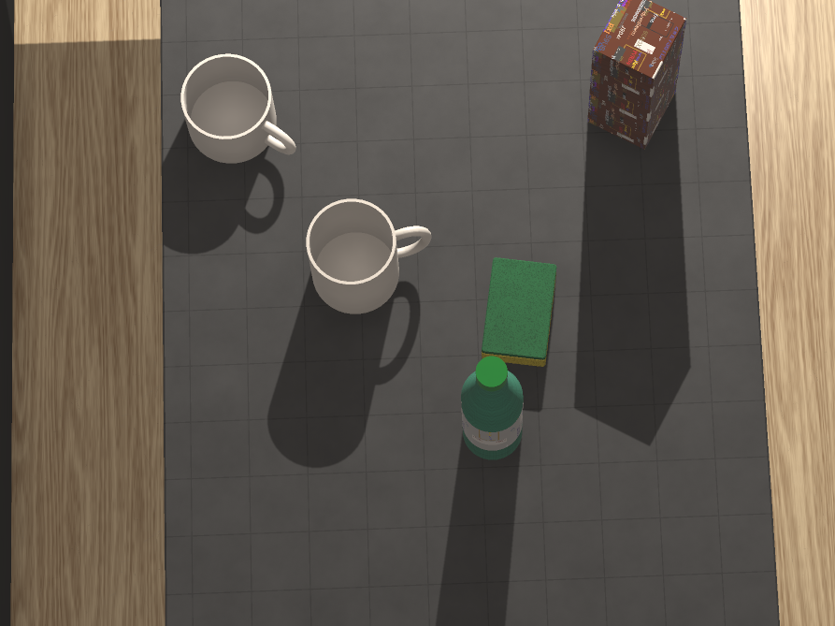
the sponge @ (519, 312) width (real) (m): 0.06
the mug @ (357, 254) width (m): 0.1
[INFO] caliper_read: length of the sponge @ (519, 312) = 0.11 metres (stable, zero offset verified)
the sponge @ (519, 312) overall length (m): 0.11
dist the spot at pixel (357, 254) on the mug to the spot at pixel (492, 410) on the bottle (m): 0.31
